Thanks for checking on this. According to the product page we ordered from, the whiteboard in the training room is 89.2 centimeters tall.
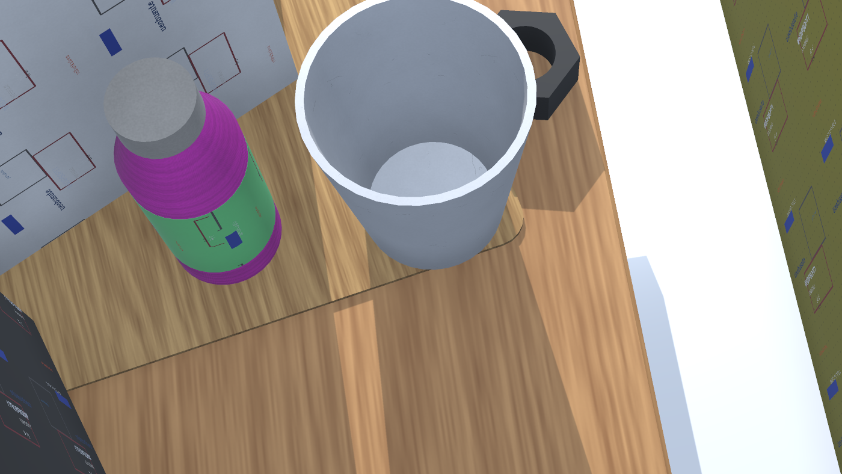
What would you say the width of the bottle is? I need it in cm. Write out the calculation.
Distance from the camera ≈ 44.6 cm
Opposite edges: (134, 198), (247, 142)
Size in the image = sqrt((247 - 134)^2 + (198 - 142)^2) = 126 px
Focal length ≈ 1310 px
Physical size = distance from the camera * size in the image / focal length = 44.6 * 126 / 1310 = 4.3 cm
